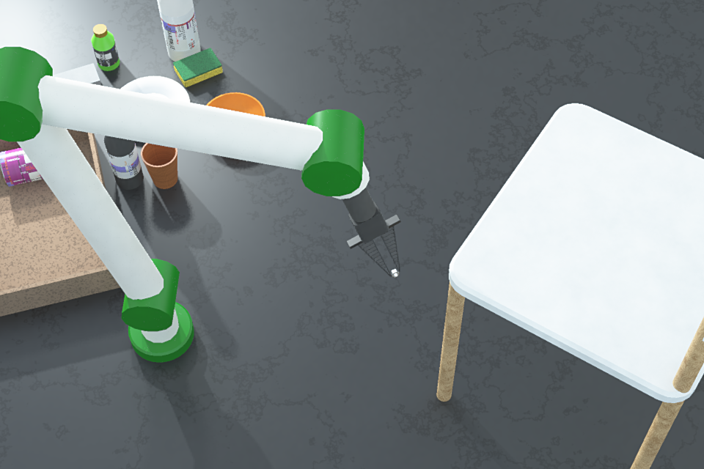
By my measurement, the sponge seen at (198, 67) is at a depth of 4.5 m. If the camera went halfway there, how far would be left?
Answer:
It works out to 2.25 m.
